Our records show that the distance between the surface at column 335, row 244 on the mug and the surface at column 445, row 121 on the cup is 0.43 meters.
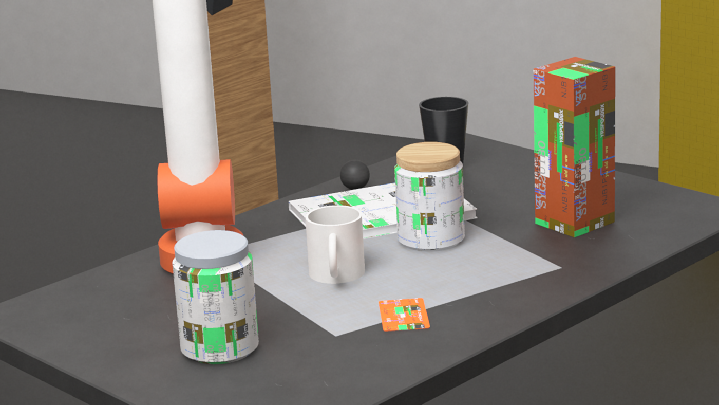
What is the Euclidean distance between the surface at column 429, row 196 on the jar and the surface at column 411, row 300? 0.17 meters.
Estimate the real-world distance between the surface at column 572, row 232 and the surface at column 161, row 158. 2.81 meters.
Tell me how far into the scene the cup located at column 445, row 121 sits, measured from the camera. 2.37 meters.
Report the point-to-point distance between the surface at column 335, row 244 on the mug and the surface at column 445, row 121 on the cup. 0.43 meters.
